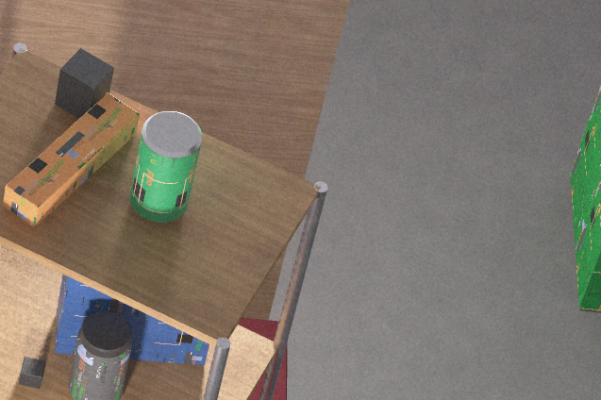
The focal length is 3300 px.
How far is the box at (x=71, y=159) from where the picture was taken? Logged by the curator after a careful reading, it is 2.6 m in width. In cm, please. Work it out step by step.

2.6 m can't be right, so I'll go by the picture.
Real span ≈ 5.6 cm
Endpoints: (54, 141), (88, 178)
Apparent span = √((88 − 54)² + (178 − 141)²) = 50 px
Distance = focal length × real span / apparent span = 3300 × 5.6 / 50 = 369.6 cm
